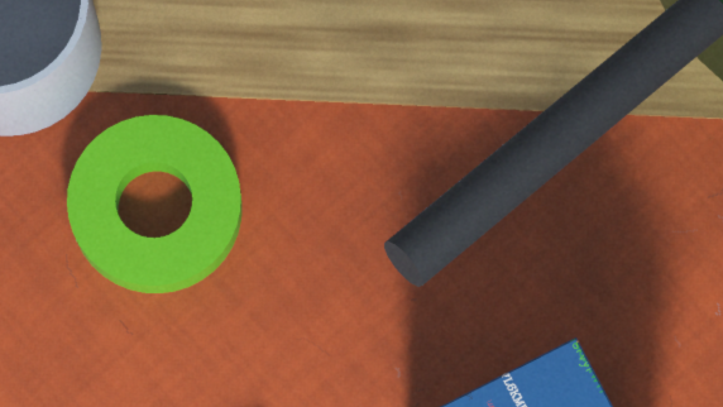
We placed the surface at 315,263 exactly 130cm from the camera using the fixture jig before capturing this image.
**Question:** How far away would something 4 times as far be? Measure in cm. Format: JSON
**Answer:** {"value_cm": 520}

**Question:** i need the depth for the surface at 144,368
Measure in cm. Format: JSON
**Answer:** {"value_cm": 129}

